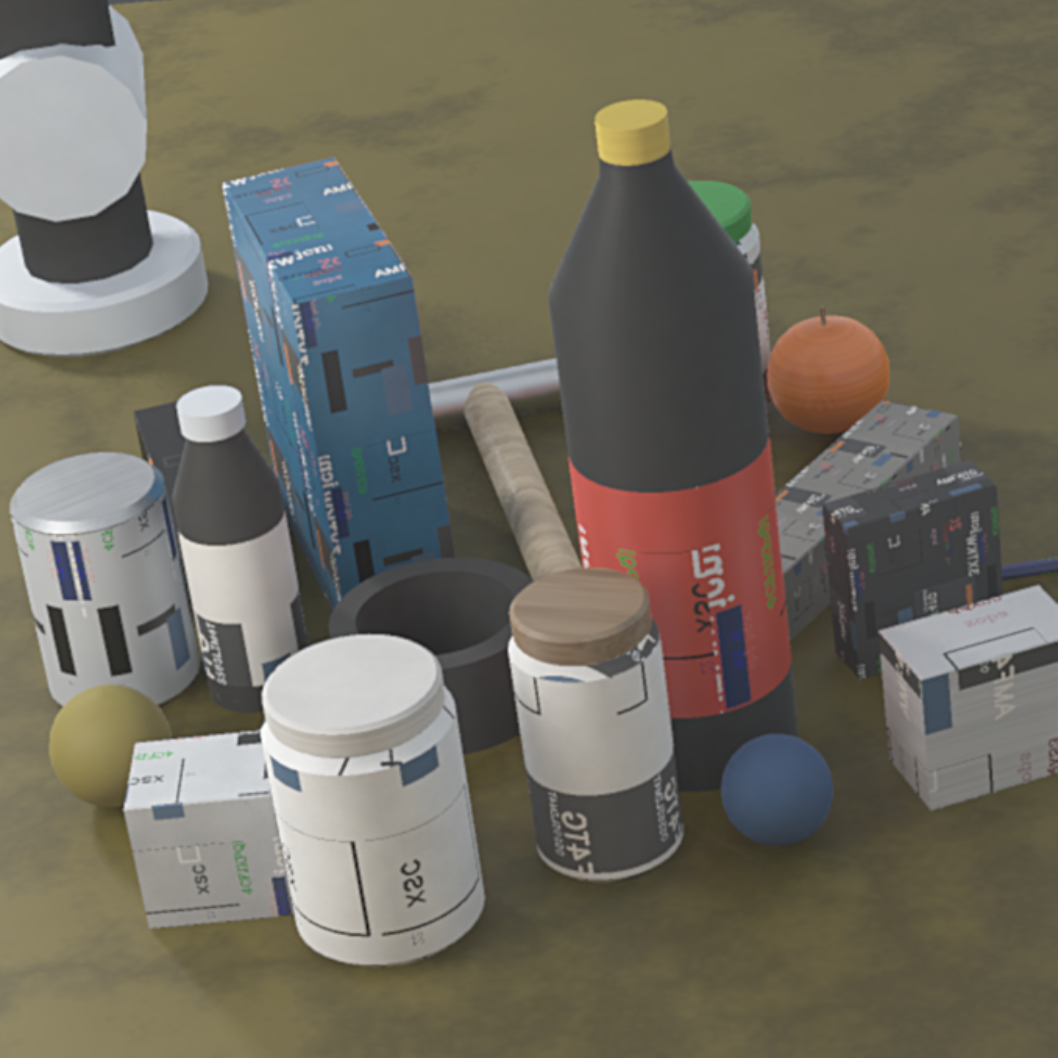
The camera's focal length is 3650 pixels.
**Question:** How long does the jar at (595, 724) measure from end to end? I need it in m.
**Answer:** 0.14

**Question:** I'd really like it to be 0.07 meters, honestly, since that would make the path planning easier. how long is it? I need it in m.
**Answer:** 0.14

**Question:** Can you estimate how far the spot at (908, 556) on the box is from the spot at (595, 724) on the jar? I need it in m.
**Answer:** 0.22

